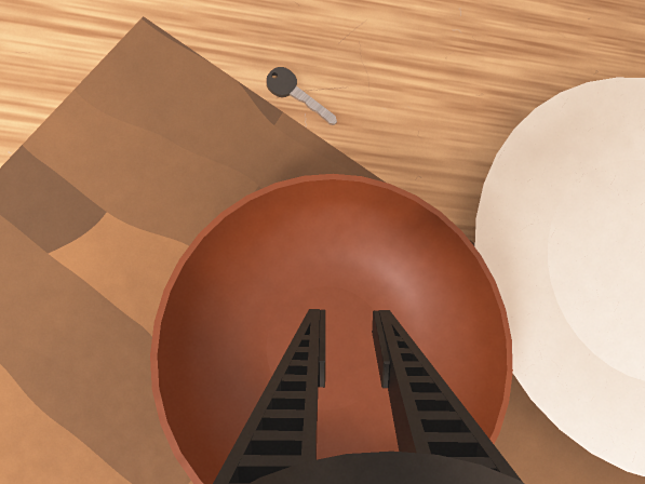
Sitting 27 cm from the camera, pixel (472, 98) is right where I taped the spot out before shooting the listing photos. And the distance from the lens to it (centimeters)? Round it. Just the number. 27
